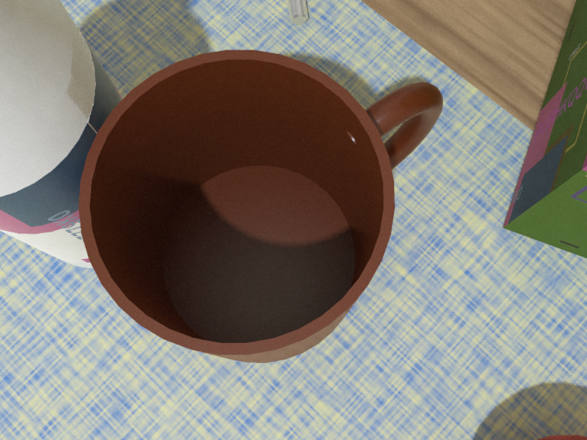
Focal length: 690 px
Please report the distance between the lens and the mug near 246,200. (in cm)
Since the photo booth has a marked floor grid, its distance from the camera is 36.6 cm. 36.6 cm
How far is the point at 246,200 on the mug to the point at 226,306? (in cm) 5.7 cm
